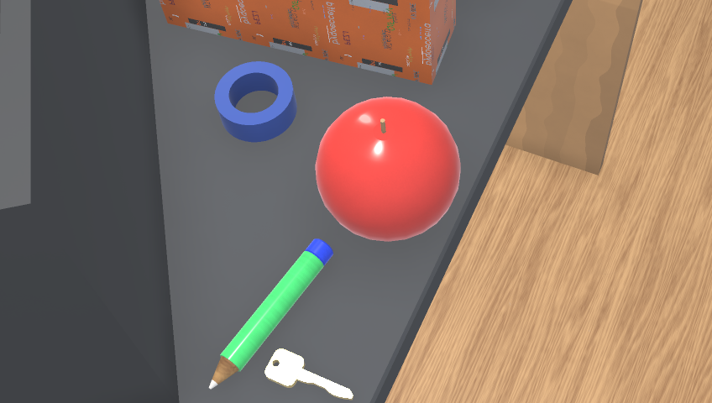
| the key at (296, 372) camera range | 21.1 inches. |
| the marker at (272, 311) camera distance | 21.4 inches. |
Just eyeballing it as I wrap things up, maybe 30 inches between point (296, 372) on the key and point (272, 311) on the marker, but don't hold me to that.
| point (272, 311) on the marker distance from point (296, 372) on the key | 1.5 inches. |
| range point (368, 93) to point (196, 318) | 7.3 inches. |
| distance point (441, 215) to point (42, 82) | 9.4 inches. |
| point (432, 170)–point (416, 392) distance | 30.5 inches. |
